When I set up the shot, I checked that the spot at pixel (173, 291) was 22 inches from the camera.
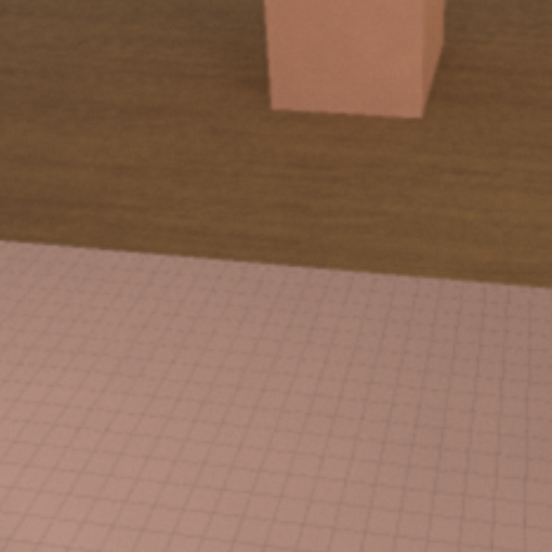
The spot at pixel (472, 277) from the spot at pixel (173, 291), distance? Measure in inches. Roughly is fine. 48 inches
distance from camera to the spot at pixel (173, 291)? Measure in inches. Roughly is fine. 22 inches
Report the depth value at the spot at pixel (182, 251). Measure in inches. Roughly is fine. 72 inches
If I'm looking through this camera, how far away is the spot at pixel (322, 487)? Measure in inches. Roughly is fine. 17 inches
